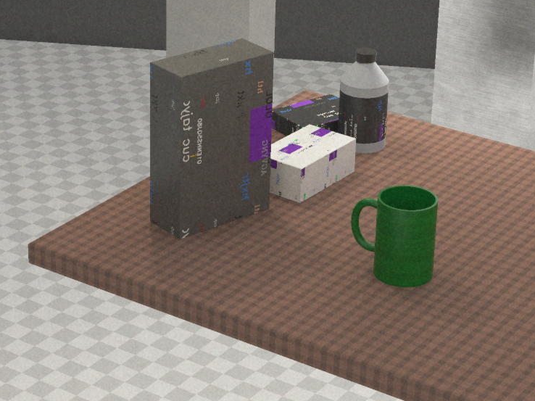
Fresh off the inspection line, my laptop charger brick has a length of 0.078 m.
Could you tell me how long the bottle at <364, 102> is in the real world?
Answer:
0.15 m
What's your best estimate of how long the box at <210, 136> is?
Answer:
0.24 m
